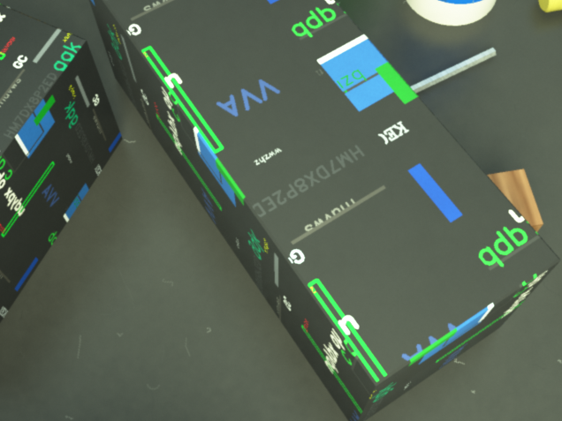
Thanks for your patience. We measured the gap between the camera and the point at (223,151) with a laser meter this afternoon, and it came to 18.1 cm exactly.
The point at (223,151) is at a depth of 18.1 cm.
